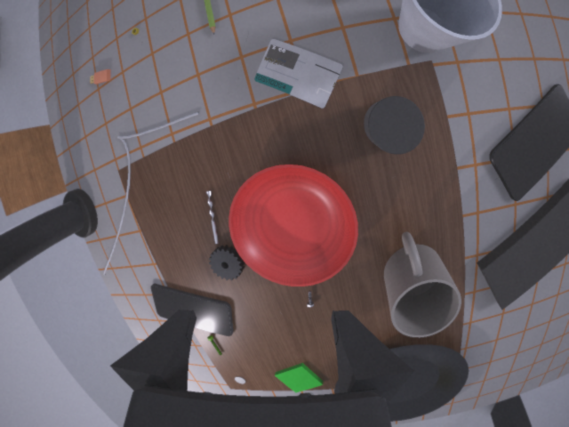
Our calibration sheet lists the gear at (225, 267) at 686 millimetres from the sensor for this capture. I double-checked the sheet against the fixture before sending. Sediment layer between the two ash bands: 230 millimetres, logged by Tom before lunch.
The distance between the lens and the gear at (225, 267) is 686 millimetres.
